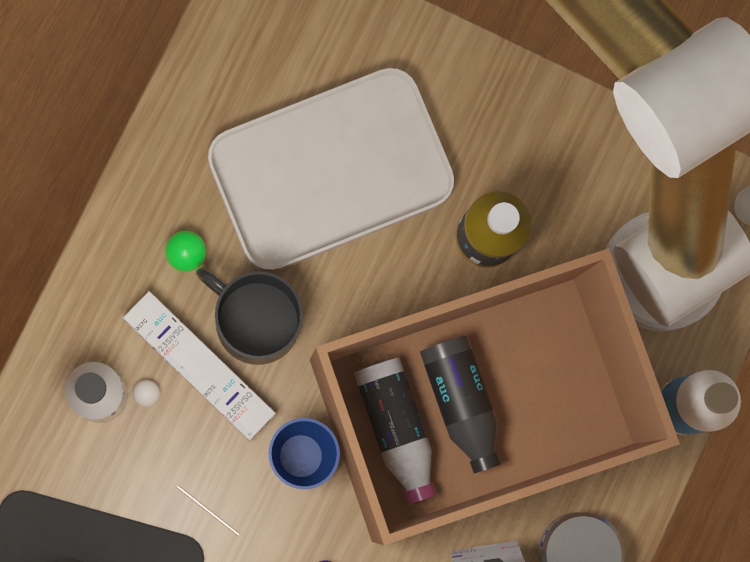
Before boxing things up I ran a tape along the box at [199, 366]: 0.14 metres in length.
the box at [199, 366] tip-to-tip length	0.14 metres.
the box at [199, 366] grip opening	0.03 metres.
